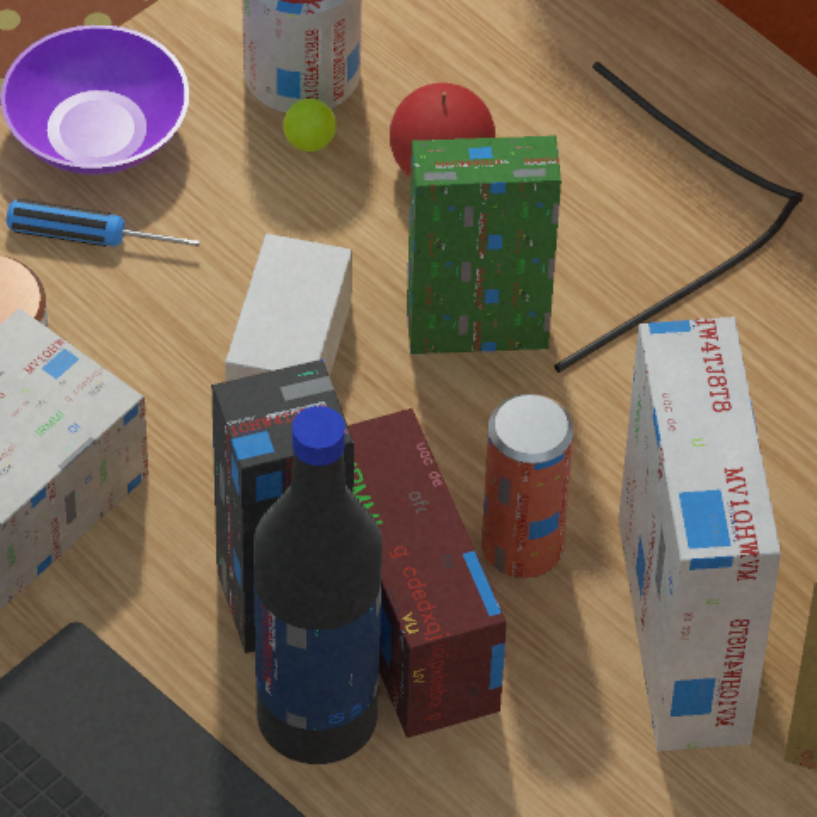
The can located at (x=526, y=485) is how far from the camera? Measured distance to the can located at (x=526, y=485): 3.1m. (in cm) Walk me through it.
Depth ≈ 310.0 cm (as stated)
There's nothing to calculate: the depth is 310.0 cm.
